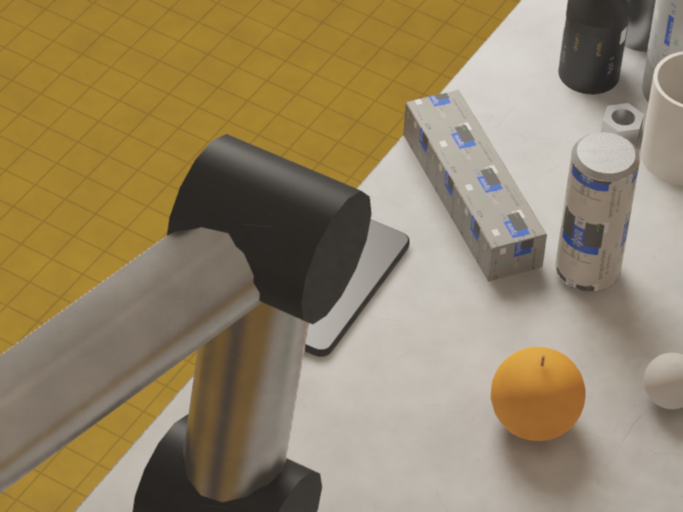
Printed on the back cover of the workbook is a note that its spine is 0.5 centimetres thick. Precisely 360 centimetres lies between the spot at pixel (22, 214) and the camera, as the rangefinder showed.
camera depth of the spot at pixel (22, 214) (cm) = 360
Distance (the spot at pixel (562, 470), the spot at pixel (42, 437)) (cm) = 57
